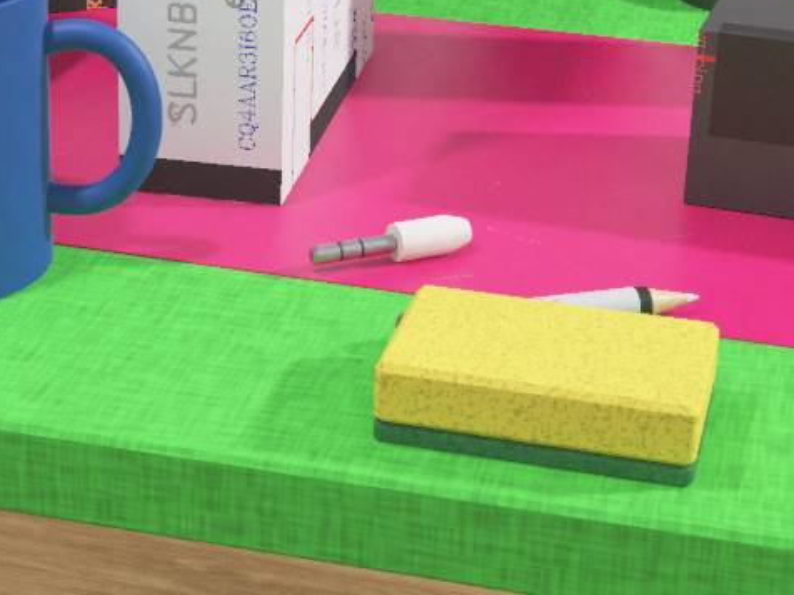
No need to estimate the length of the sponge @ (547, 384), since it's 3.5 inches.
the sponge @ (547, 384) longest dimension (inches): 3.5
